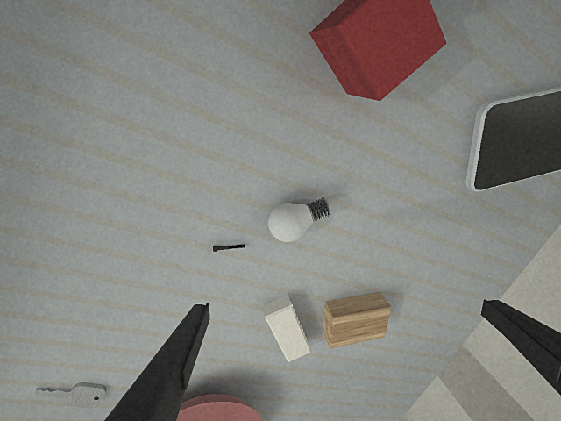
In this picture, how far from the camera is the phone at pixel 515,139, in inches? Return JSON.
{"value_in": 9.2}
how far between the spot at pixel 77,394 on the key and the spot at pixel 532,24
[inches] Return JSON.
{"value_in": 17}
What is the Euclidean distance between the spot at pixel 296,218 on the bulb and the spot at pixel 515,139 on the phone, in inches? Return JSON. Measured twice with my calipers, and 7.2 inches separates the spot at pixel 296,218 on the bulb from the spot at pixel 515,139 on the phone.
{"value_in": 7.2}
